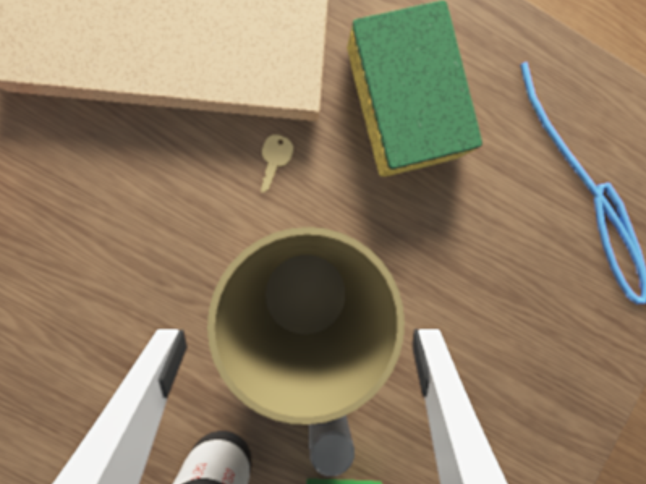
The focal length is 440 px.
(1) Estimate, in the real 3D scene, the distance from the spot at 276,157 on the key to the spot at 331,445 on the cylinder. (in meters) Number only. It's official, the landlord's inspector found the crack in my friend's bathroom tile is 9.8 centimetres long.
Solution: 0.185
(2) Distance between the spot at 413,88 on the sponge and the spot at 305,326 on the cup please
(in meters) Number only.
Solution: 0.171
